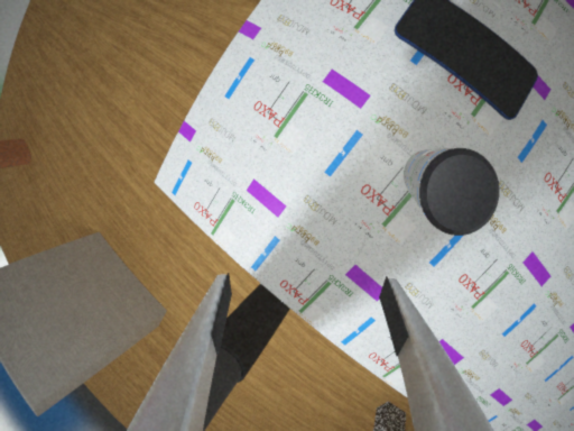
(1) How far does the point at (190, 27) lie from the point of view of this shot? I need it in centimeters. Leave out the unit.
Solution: 115
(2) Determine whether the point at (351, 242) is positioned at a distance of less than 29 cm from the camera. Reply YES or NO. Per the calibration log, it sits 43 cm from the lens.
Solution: NO
